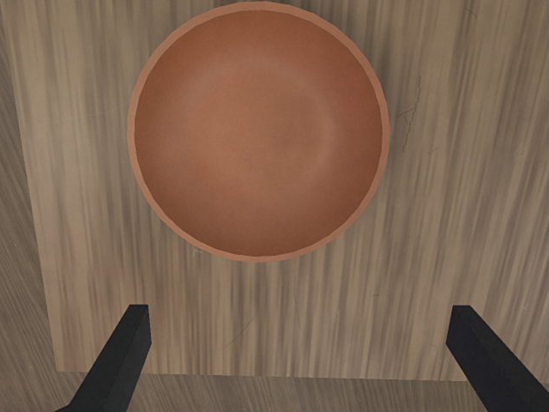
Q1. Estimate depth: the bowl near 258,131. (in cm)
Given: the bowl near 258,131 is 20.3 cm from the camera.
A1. 20.3

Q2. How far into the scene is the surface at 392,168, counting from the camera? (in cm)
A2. 21.5

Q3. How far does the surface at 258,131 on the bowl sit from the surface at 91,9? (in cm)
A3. 8.9

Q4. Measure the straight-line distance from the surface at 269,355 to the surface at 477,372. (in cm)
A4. 15.6

